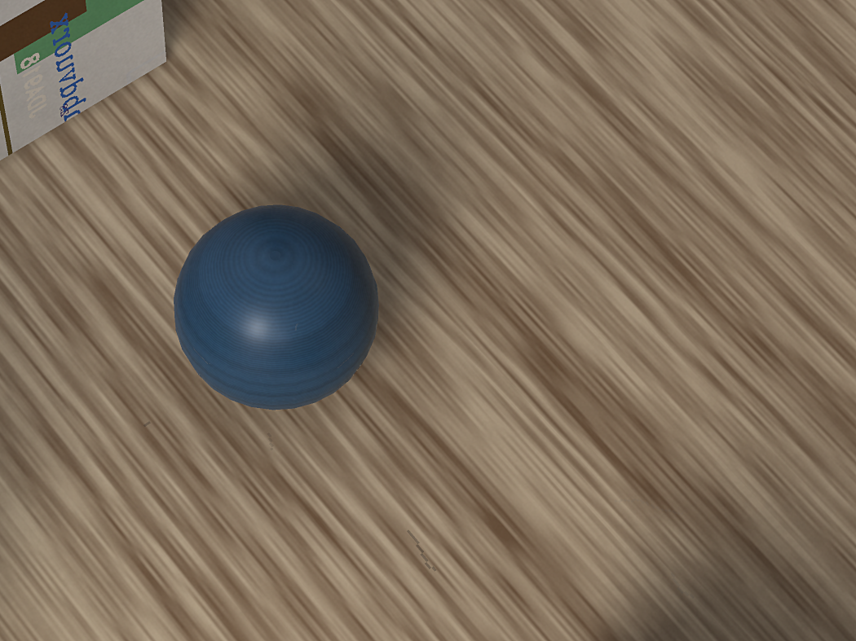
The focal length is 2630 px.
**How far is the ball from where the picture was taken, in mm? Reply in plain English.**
Around 414 mm.

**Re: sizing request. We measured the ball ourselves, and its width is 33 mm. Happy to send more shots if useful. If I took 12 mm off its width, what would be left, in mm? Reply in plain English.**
Going by the figure you gave, it's 21 mm.

